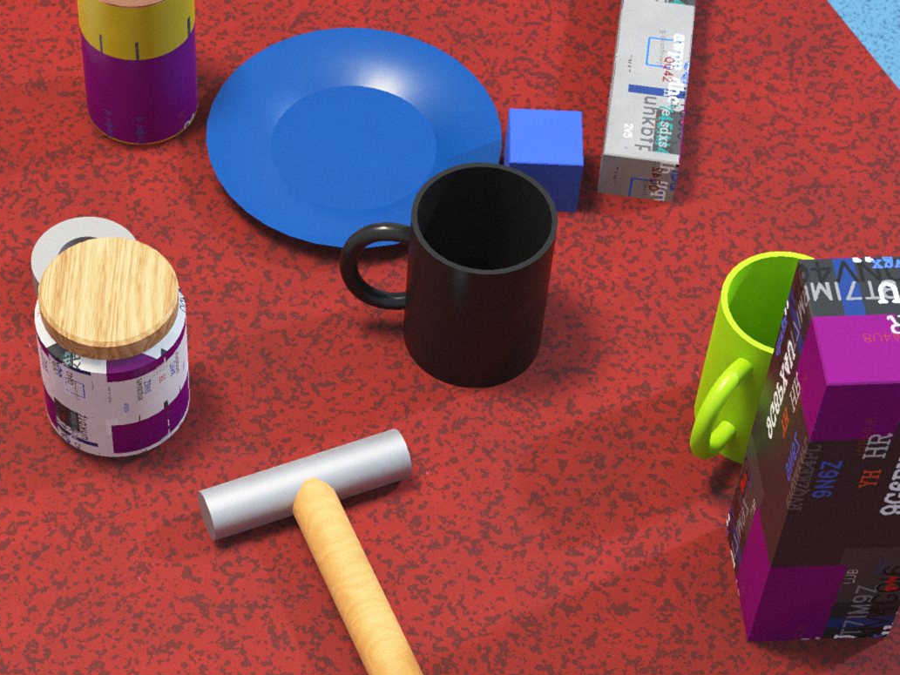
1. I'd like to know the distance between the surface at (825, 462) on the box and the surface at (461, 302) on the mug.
~9.4 inches
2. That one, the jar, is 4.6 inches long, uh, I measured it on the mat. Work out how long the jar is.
4.6 inches
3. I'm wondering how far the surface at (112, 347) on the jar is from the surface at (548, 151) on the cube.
~11.9 inches
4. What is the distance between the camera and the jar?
~47.3 inches
